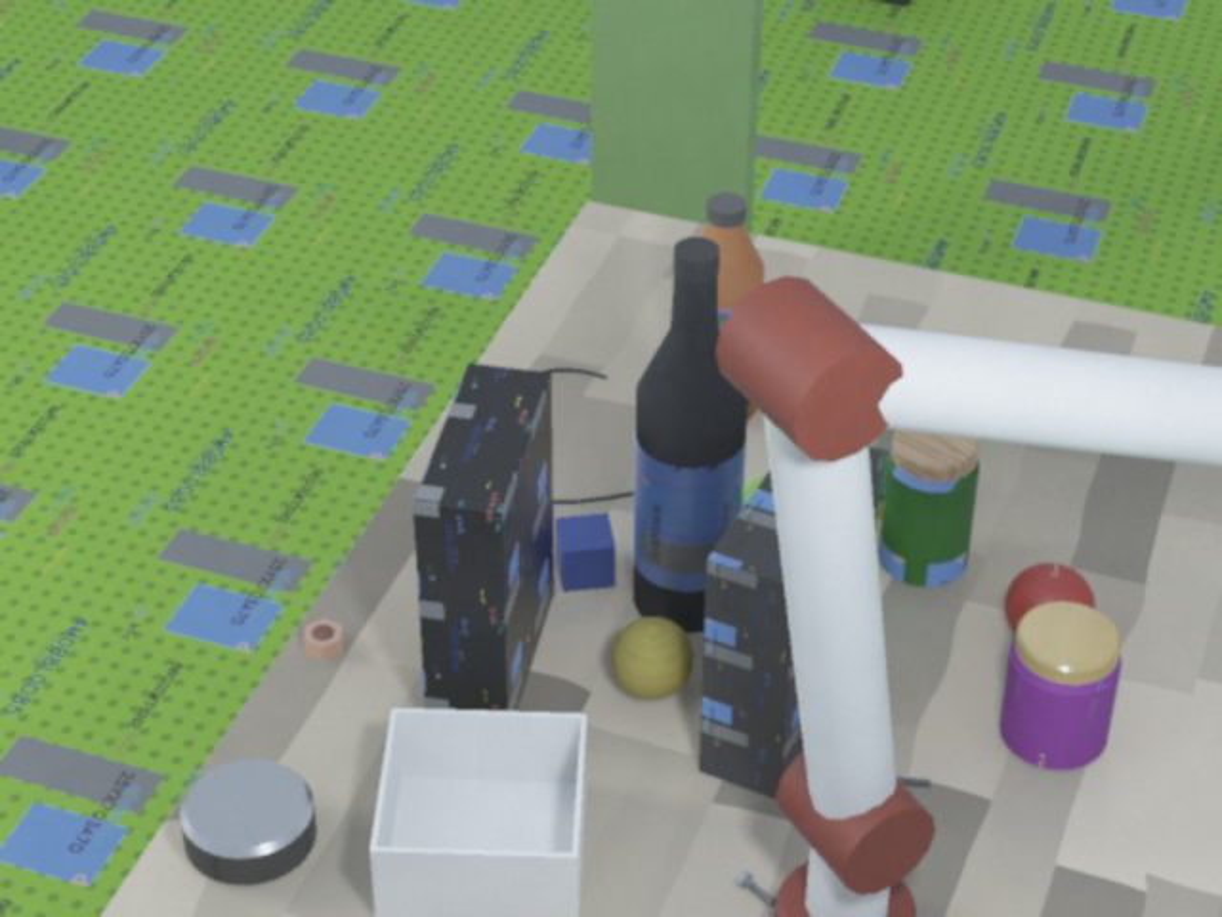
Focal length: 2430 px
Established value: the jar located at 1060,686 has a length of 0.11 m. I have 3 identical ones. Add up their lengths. That would be 0.33 m.
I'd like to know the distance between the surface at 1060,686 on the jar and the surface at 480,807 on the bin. It comes to 0.38 m.
